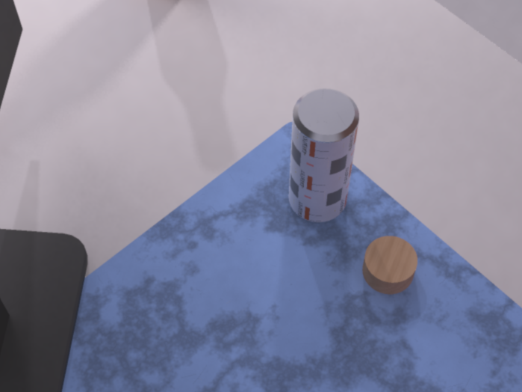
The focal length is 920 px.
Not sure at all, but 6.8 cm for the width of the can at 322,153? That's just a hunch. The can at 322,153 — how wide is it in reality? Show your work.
Depth ≈ 75.3 cm
Endpoints: (290, 153), (352, 157)
Apparent size = √((352 − 290)² + (157 − 153)²) = 62 px
Real size = depth × apparent size ÷ focal length = 75.3 × 62 ÷ 920 = 5.1 cm
